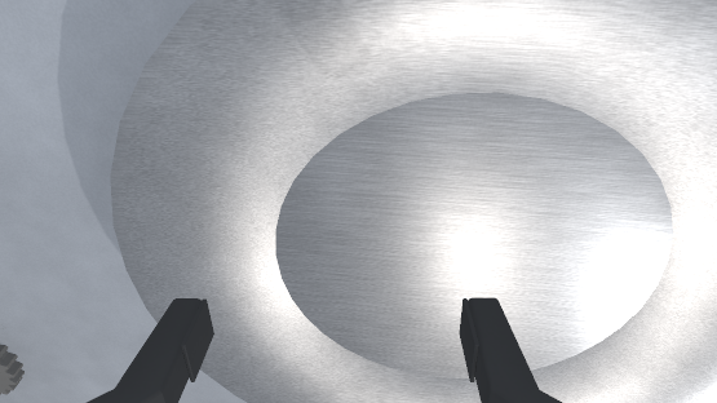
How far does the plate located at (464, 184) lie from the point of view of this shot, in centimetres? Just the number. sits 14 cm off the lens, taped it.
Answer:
14
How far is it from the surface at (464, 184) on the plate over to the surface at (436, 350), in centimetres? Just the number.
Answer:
8.1
